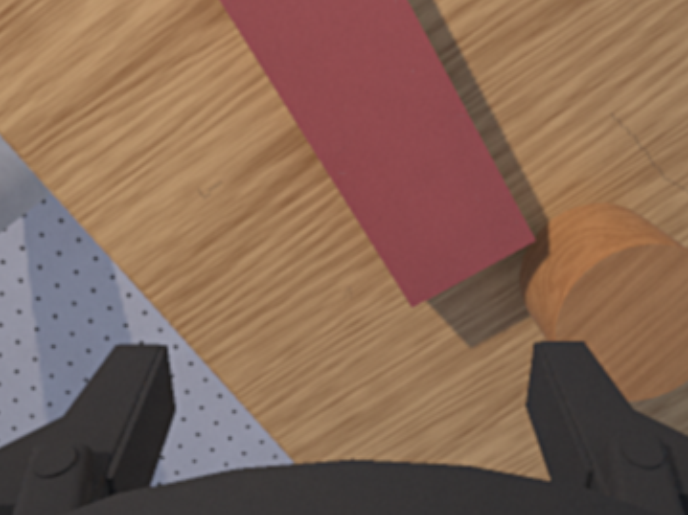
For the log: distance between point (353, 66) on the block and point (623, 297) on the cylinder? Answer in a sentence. I get 83 mm.
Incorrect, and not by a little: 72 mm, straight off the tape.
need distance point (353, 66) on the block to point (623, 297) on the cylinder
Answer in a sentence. It comes to 72 mm.
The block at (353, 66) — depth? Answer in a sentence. It's 125 mm away.
